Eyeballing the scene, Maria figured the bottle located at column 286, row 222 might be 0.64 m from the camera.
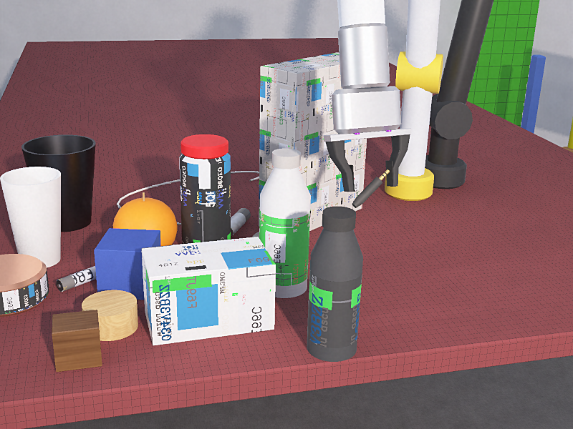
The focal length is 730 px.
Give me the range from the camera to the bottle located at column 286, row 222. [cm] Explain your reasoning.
Actual size ≈ 16.3 cm
Edges: (281, 297), (287, 149)
Size in the image = √((287 - 281)² + (297 - 149)²) = 148 px
Depth = focal length × actual size / size in the image = 730 × 16.3 / 148 = 80.4 cm
